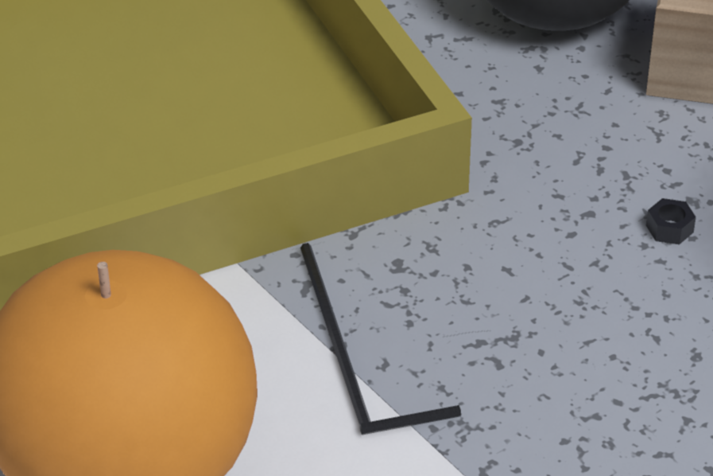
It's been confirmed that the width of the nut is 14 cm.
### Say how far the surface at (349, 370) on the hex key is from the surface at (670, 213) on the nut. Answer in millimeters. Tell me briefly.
Just about 119 millimetres.

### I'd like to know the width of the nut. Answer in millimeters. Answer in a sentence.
Roughly 14 millimetres. The 14 cm figure must have the wrong number or unit.

